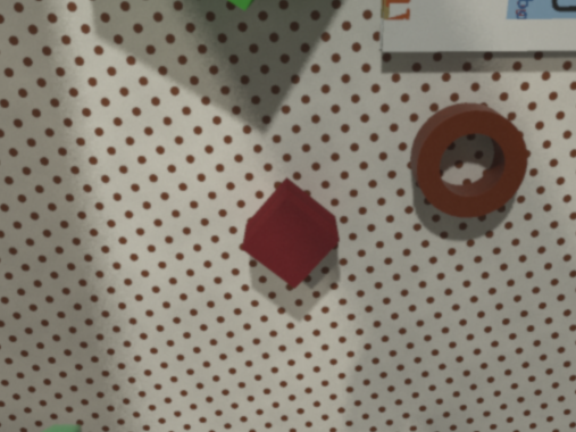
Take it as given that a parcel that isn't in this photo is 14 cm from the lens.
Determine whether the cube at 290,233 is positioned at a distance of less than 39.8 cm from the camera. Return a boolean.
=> True
